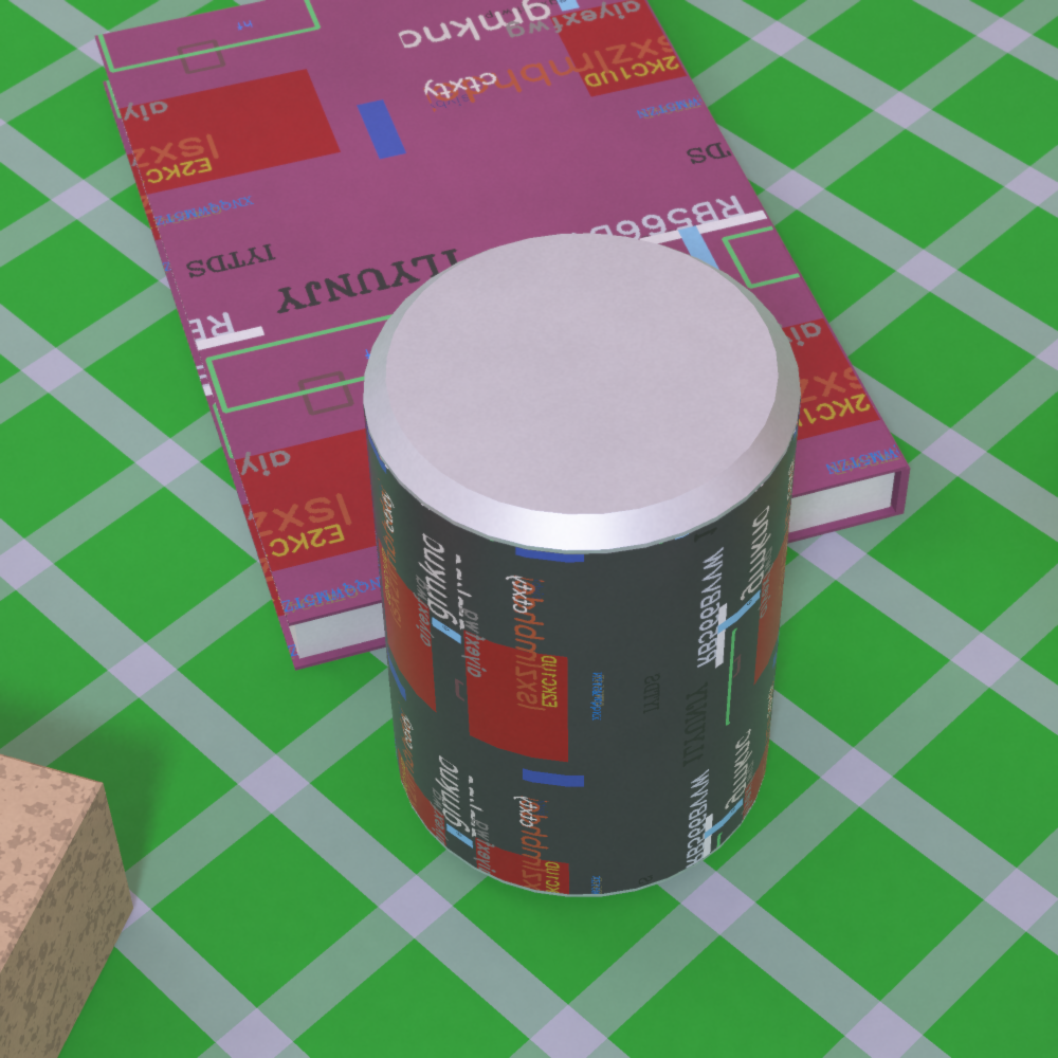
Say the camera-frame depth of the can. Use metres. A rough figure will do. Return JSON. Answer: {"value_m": 0.41}
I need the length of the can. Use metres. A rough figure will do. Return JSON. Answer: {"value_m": 0.13}
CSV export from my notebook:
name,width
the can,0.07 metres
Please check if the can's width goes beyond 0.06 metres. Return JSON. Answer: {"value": true}
